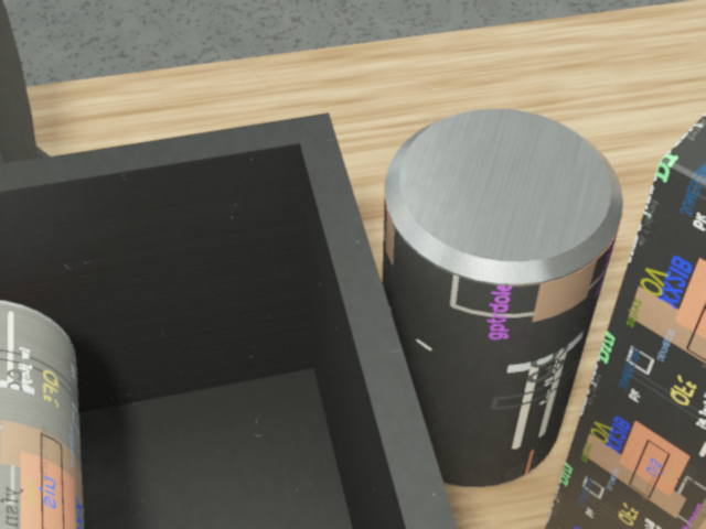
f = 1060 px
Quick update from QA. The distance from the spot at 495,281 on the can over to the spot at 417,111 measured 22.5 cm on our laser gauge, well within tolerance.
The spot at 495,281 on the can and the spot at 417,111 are 22.5 cm apart.
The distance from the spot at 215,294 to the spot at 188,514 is 7.6 cm.
